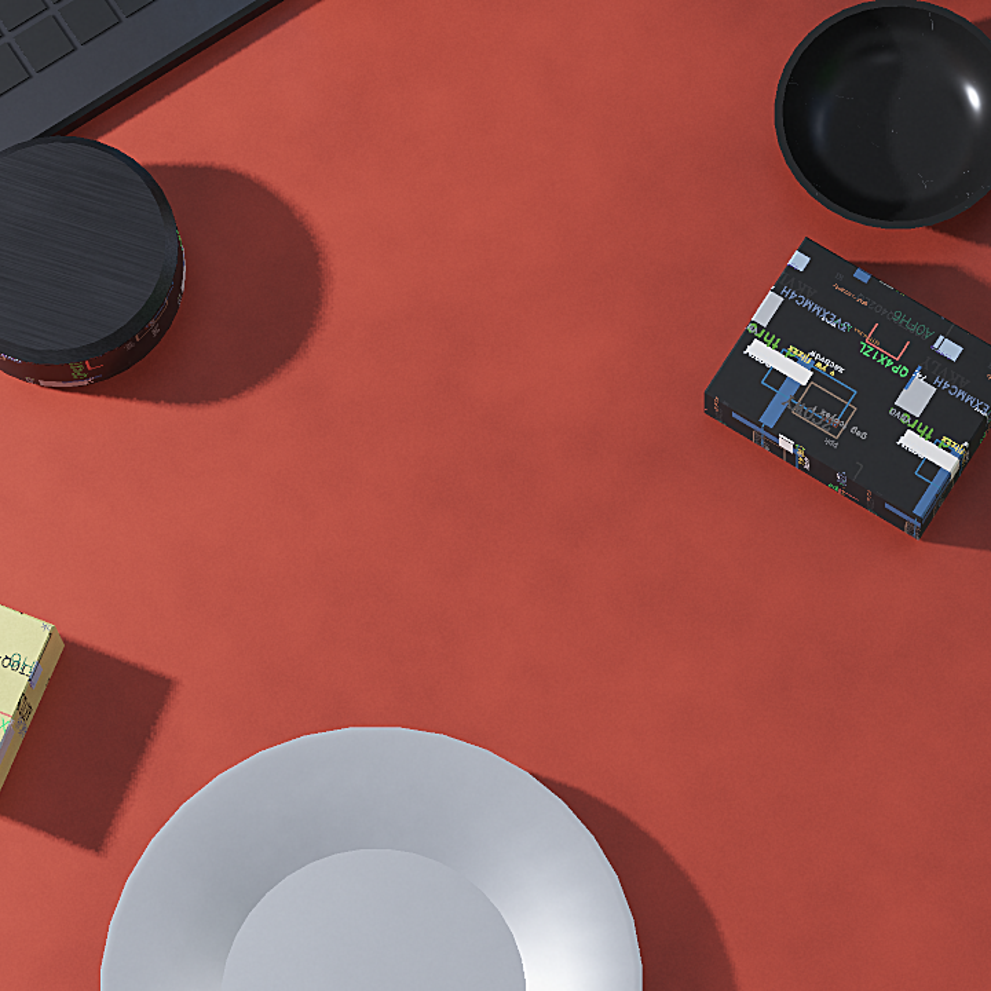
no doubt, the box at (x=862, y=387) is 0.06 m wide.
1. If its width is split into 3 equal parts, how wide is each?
0.02 m.
